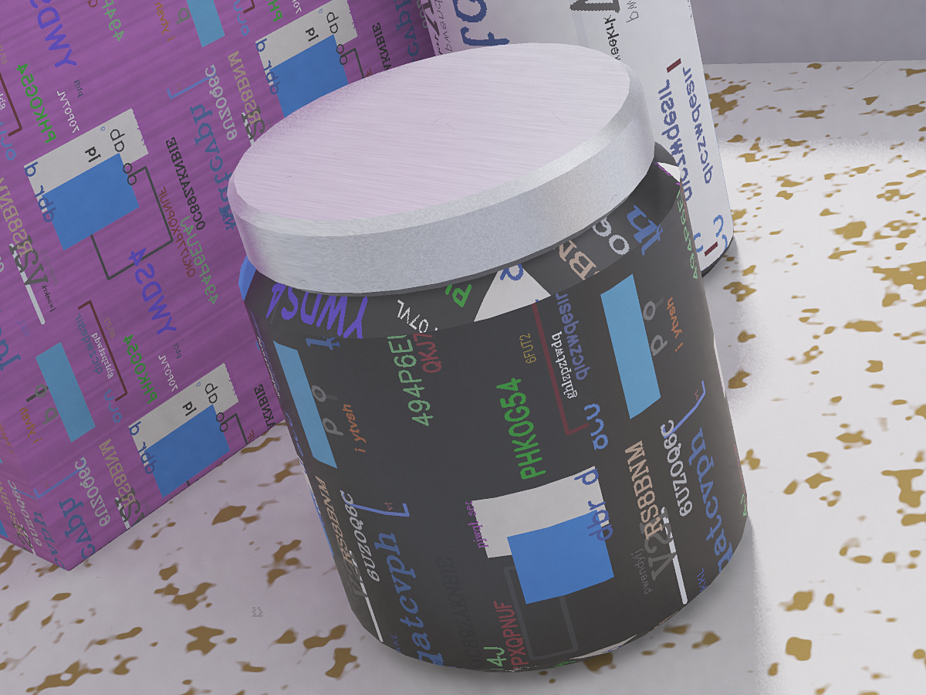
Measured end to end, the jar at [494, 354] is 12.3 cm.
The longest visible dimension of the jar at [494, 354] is 12.3 cm.
